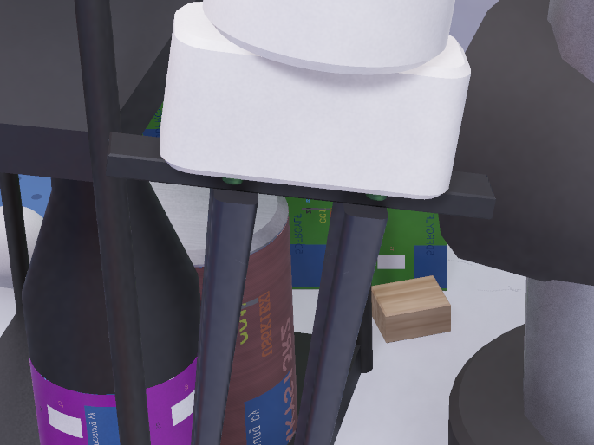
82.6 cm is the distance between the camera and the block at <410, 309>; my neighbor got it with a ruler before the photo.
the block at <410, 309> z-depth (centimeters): 82.6
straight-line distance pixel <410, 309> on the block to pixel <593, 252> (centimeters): 18.3
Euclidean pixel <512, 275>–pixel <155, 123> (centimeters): 17.3
